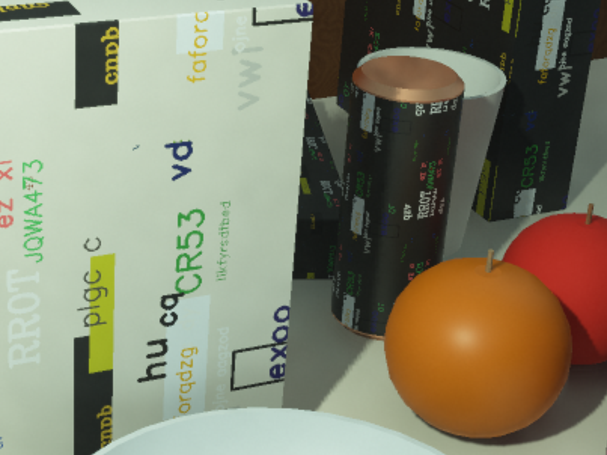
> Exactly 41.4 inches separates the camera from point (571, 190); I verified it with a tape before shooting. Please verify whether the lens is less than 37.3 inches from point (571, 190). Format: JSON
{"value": false}
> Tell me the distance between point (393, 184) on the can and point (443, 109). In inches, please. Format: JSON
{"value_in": 1.9}
